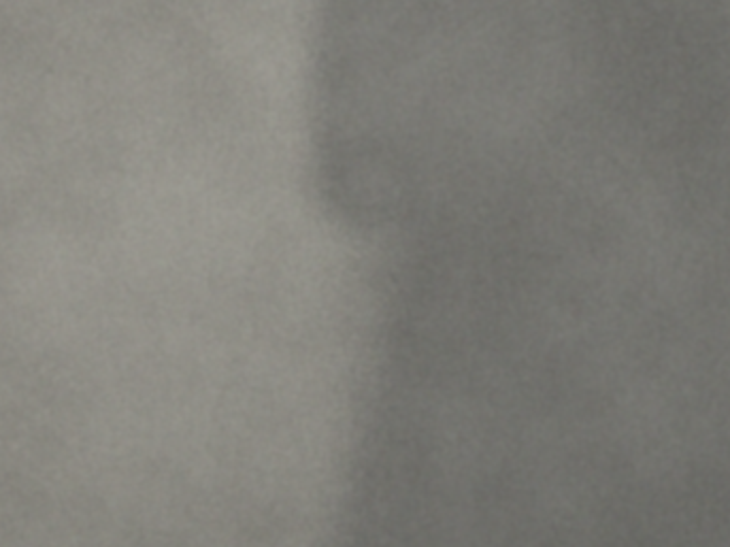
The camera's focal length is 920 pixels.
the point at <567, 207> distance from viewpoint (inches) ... 6.8
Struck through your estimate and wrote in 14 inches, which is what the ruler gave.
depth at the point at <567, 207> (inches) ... 14
